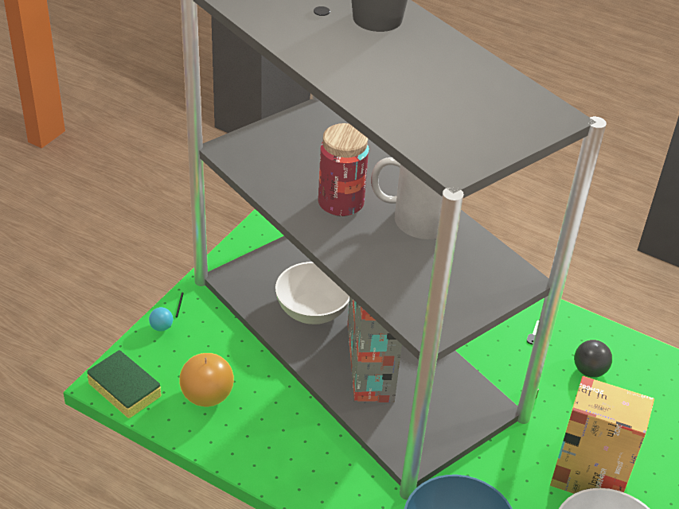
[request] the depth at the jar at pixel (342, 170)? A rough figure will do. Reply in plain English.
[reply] Depth: 1.5 m.
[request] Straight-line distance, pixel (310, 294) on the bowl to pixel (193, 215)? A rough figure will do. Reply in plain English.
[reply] About 0.2 m.
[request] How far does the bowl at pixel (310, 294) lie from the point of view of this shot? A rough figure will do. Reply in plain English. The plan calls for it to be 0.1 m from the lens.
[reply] 1.8 m.
